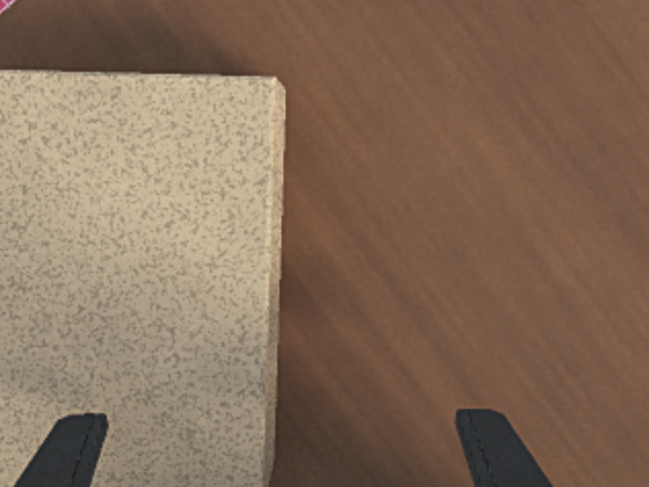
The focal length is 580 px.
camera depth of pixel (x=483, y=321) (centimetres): 15
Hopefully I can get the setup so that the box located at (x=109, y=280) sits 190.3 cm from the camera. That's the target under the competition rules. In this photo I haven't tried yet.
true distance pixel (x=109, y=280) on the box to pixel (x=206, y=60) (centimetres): 5.9
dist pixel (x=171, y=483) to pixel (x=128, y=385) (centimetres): 2.4
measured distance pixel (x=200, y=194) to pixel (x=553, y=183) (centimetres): 8.6
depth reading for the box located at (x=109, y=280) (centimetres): 12.2
